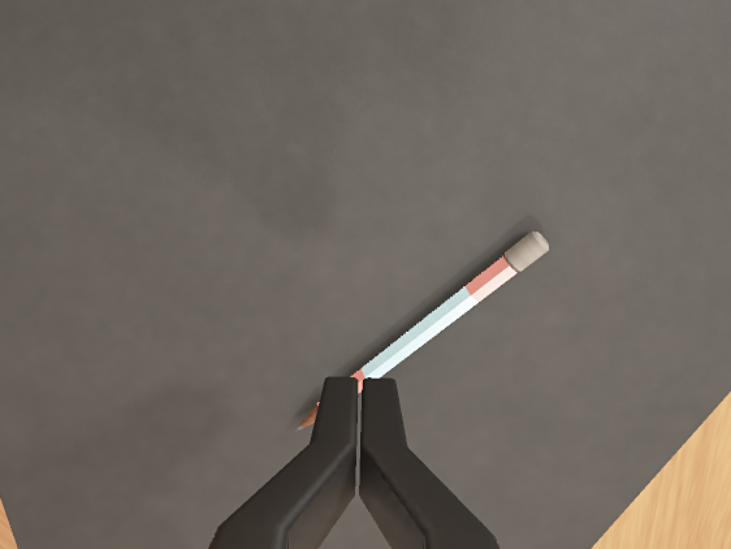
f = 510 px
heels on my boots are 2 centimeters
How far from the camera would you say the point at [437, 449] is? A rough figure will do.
about 22 centimeters
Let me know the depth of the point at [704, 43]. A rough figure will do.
about 13 centimeters
